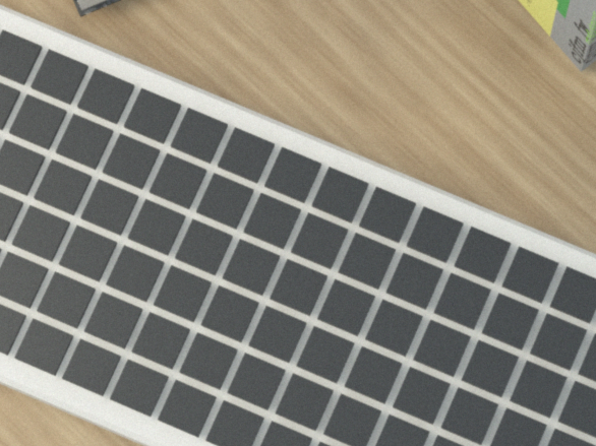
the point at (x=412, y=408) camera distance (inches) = 33
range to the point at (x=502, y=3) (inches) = 35
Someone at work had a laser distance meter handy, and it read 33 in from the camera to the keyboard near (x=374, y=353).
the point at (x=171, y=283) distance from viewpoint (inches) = 33
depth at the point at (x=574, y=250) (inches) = 33
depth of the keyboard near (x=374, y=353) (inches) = 33
